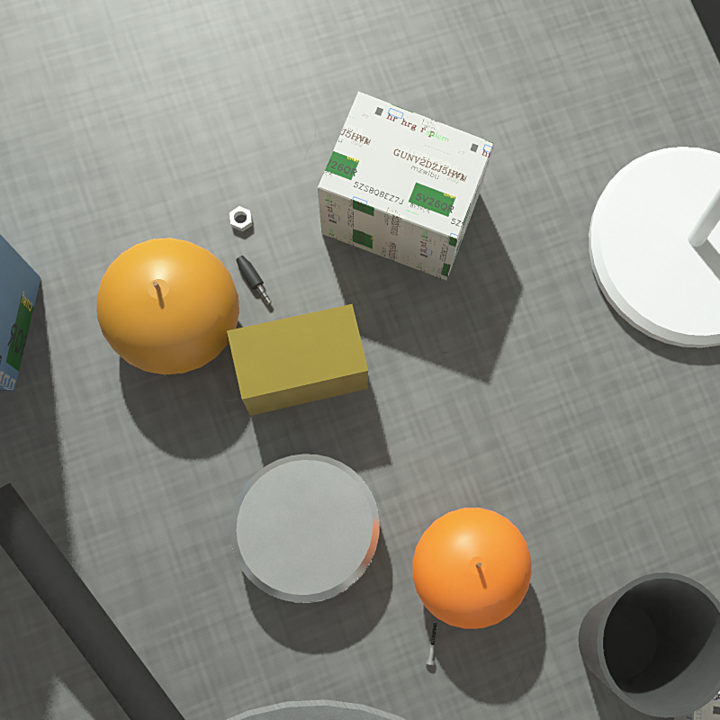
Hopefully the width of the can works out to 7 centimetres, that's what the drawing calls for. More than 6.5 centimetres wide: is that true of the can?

Yes

